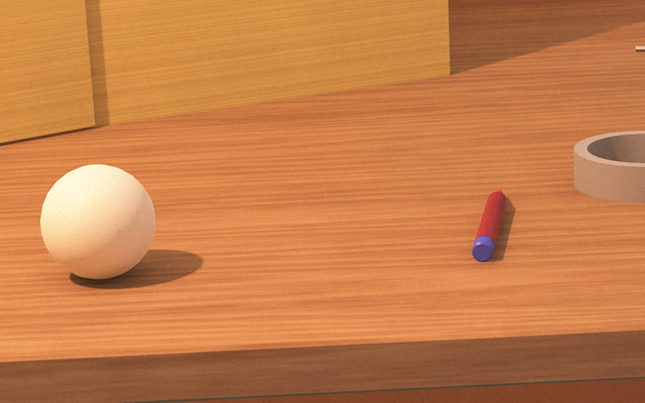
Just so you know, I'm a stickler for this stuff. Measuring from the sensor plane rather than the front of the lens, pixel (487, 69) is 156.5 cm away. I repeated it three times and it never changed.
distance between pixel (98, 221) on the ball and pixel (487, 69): 61.7 cm
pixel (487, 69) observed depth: 156.5 cm
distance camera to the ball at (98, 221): 102.5 cm
